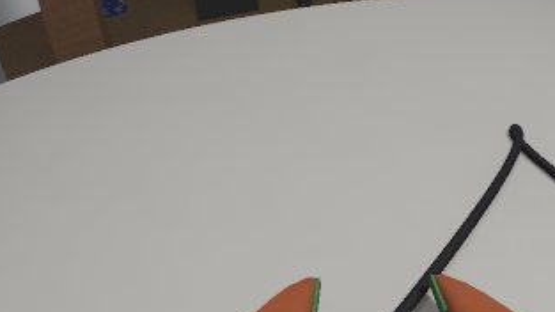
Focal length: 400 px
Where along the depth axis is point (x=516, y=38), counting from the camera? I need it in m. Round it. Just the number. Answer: 0.36
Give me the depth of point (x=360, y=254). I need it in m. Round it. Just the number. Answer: 0.18
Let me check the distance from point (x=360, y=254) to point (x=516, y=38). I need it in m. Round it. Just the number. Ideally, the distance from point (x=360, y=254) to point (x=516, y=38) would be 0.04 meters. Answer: 0.33
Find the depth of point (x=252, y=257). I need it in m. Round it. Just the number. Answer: 0.18
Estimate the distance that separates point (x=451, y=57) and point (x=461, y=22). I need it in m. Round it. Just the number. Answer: 0.11
